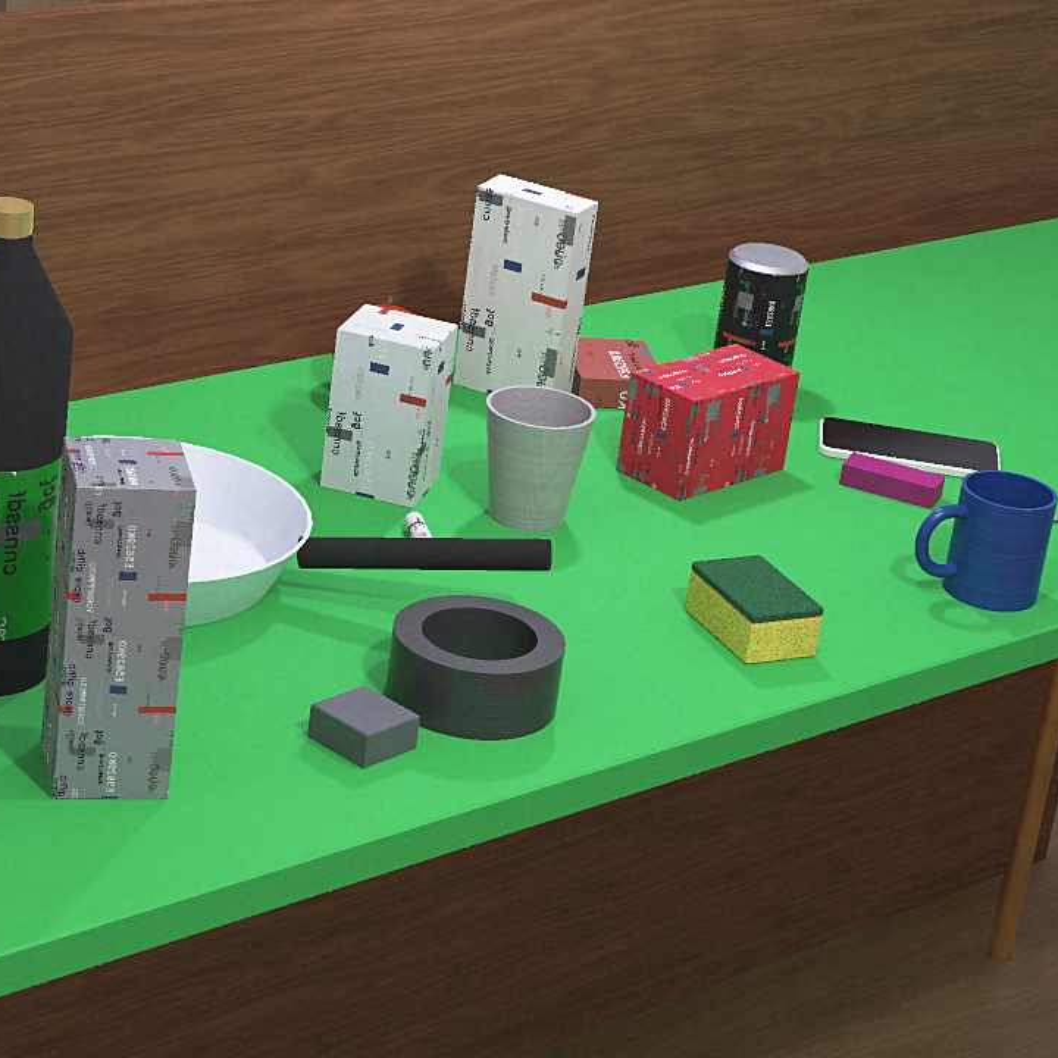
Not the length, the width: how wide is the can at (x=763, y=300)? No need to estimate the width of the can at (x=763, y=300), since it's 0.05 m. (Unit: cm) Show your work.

True size ≈ 5.0 cm (your figure)
Answer: 5.0 cm
